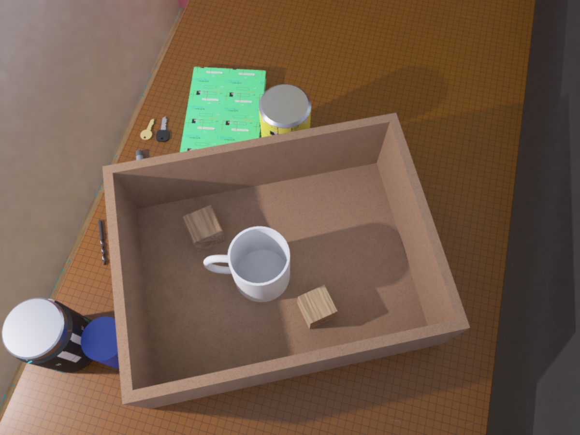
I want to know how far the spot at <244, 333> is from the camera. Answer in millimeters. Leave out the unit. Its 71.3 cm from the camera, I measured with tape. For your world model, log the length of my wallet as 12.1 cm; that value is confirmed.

713

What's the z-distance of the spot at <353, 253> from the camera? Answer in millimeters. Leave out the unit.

758

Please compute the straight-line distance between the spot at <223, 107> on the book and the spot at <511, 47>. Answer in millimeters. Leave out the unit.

512

